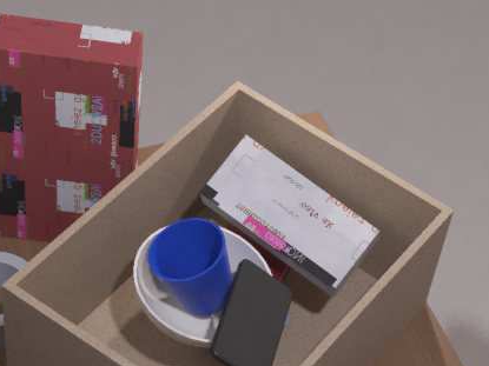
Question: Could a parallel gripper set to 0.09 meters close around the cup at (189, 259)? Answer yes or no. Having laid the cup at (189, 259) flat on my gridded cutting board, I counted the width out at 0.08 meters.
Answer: Yes

